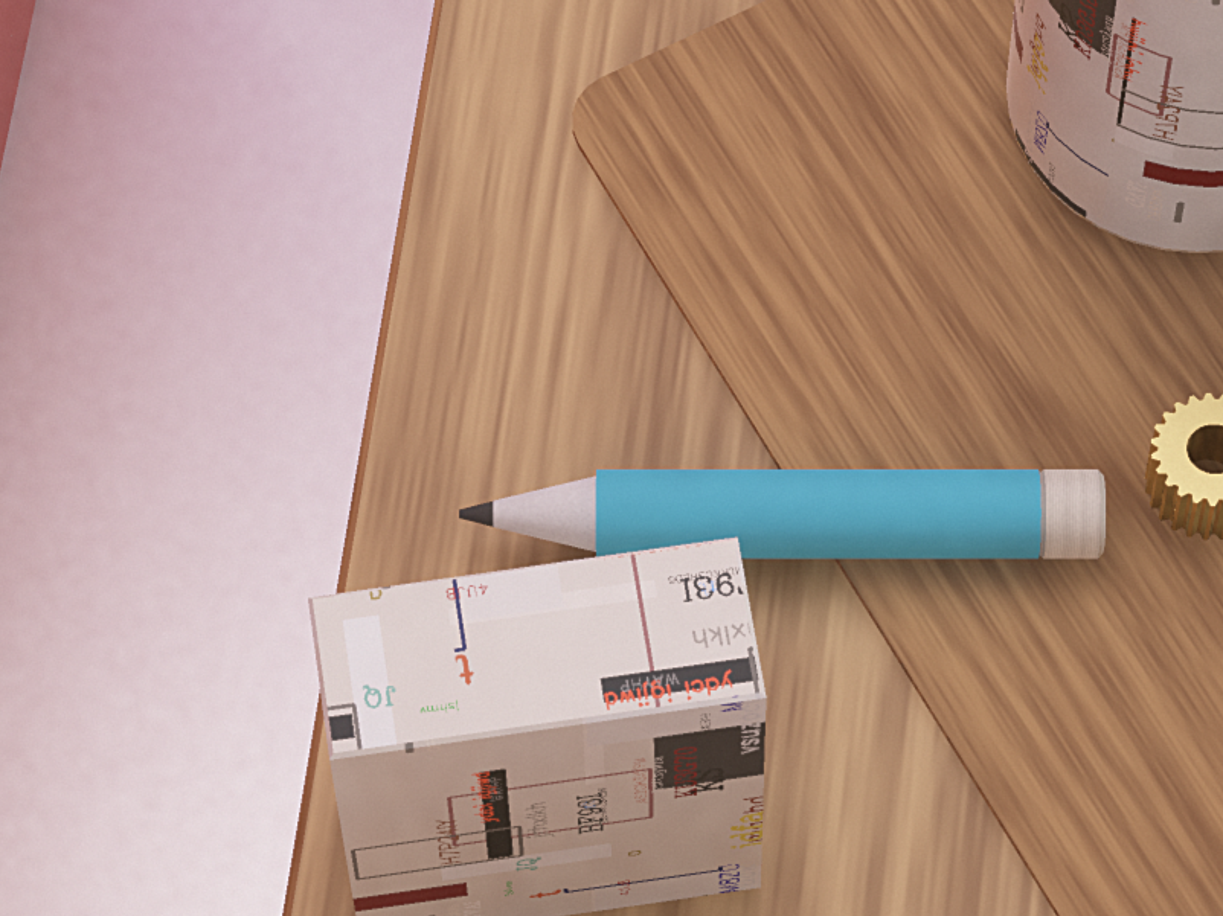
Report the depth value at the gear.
94 centimetres

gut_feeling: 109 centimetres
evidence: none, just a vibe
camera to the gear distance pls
94 centimetres

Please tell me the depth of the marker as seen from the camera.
92 centimetres

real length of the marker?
12 centimetres

